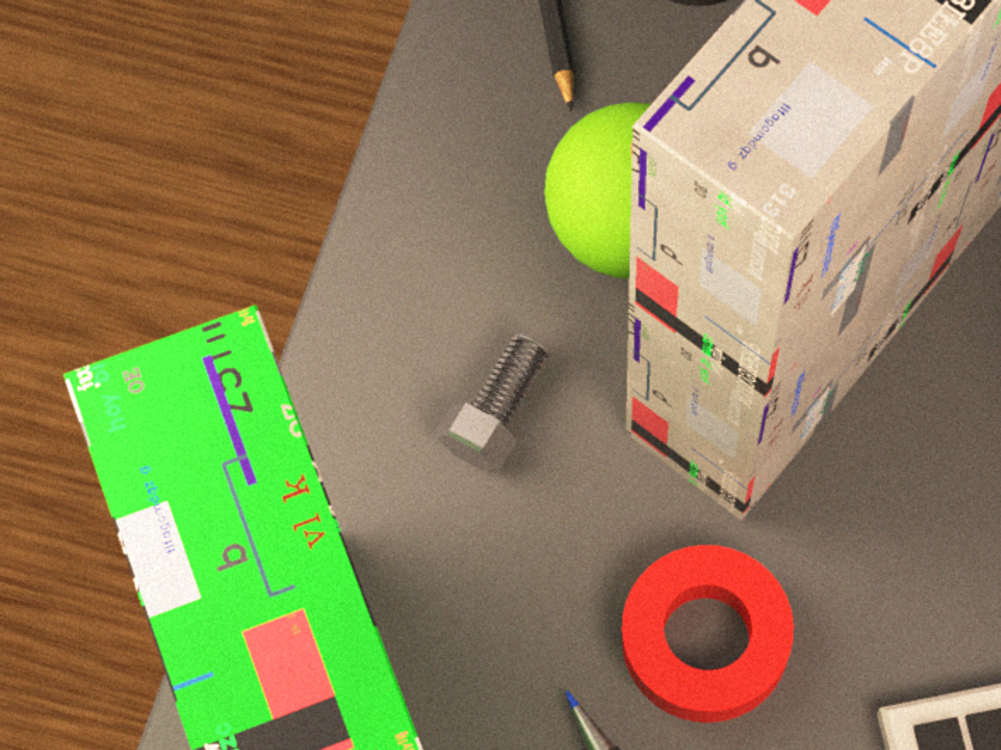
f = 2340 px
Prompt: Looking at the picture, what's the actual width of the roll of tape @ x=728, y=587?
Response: 0.061 metres.

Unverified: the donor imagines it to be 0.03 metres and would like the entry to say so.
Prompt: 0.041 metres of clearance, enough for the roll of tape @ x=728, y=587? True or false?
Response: False.

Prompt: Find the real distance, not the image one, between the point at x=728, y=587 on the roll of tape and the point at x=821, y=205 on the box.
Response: 0.243 metres.

